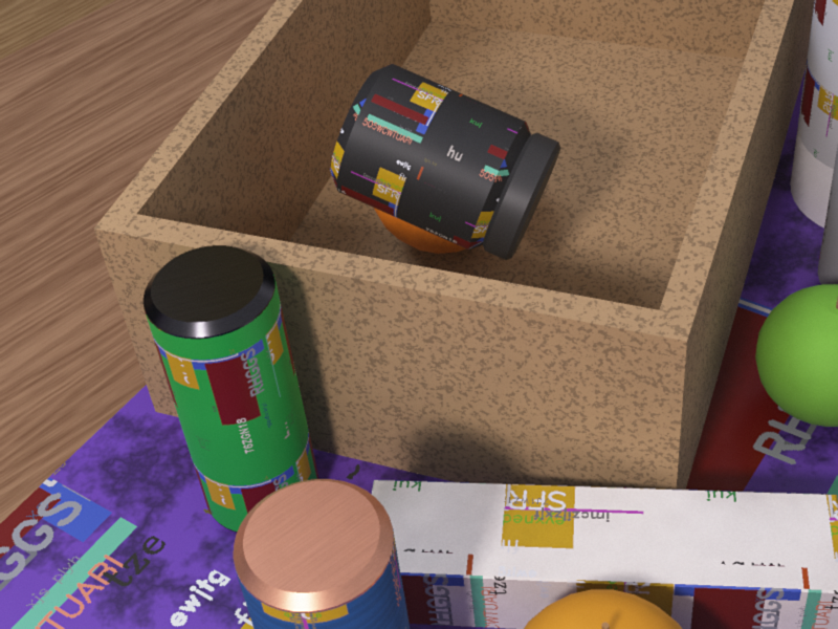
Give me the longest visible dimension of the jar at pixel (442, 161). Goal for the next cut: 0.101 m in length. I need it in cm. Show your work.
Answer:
Distance ≈ 60.5 cm
Endpoints: (346, 118), (538, 203)
Size in the image = √((538 − 346)² + (203 − 118)²) = 210 px
Focal length ≈ 1330 px
Real size = distance × size in the image / focal length = 60.5 × 210 / 1330 = 9.6 cm
